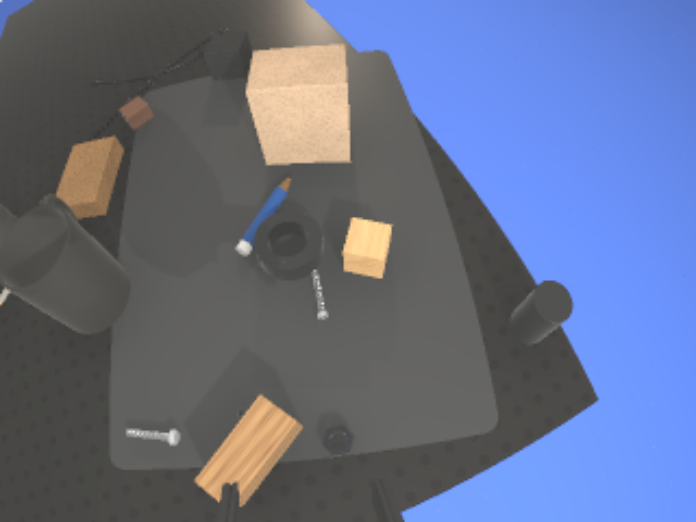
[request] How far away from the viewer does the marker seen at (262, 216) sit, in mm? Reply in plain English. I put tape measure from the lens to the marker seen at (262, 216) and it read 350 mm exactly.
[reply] I'll go with the given 350 mm.
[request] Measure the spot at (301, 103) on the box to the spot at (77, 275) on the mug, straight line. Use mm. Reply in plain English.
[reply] It comes to 213 mm.
